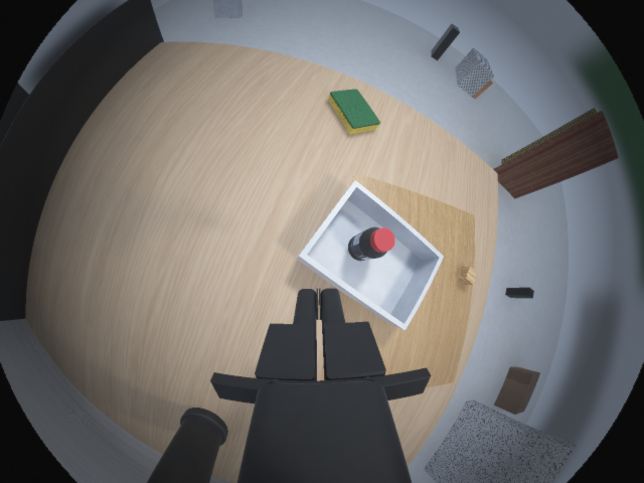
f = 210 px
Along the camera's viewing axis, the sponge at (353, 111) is 0.363 m out.
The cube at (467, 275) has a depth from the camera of 0.355 m.
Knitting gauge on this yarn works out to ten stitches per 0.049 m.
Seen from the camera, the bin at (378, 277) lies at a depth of 0.344 m.
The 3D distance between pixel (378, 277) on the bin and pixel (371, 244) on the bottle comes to 0.101 m.
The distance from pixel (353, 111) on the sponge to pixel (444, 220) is 0.288 m.
